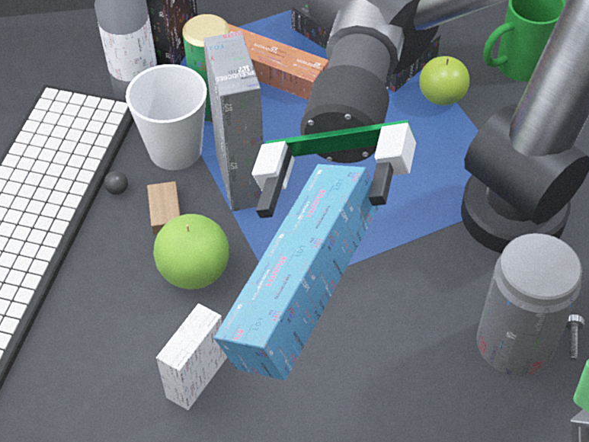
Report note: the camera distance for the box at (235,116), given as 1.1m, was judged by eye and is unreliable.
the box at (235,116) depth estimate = 1.001m.
